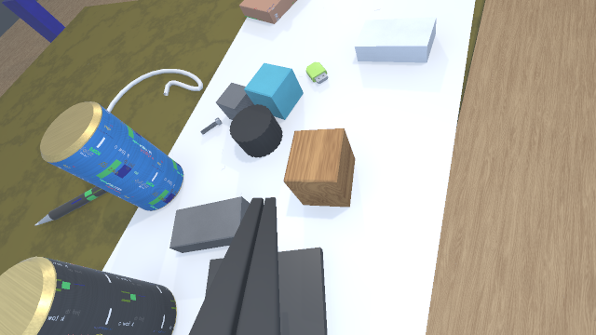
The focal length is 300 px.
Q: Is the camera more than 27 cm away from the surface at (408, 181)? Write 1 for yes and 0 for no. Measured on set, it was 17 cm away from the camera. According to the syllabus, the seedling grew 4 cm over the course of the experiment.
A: 0
